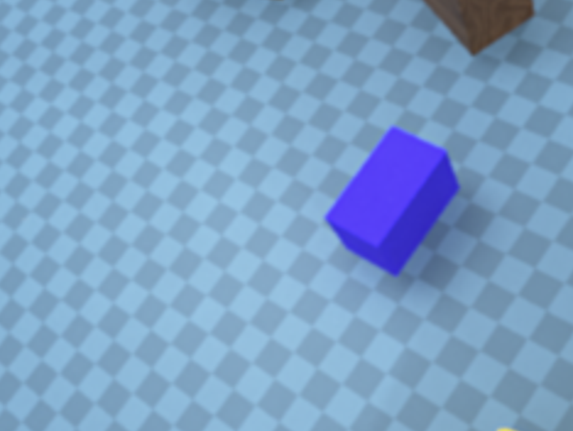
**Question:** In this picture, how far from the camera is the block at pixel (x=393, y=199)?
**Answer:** 310 mm

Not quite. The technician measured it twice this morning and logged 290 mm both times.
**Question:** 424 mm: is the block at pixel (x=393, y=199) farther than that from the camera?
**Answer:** No

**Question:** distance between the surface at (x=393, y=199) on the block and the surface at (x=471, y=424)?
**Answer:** 86 mm

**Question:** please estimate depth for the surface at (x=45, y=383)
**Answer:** 345 mm

